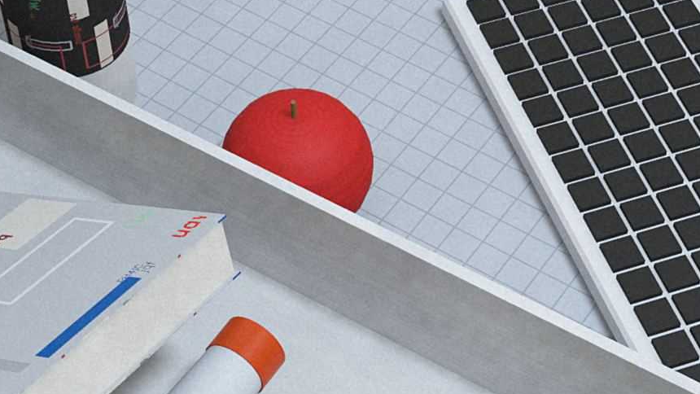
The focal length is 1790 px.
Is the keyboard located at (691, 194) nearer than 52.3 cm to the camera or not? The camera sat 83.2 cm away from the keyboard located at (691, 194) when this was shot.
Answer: no
